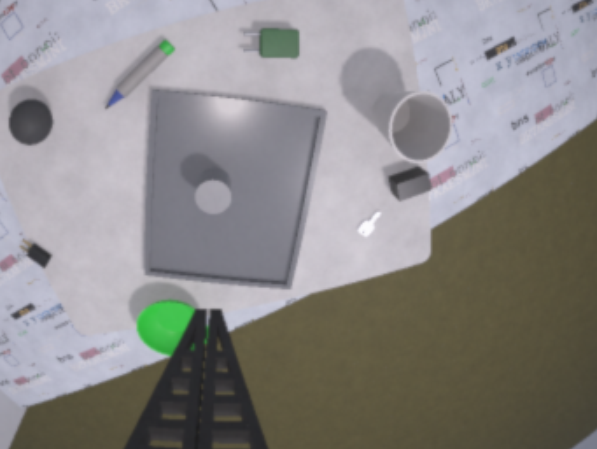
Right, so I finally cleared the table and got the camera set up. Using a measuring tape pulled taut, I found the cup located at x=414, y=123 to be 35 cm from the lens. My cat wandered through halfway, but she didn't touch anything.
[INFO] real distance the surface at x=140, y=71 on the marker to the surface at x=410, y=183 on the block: 27 cm
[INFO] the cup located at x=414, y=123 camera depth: 35 cm
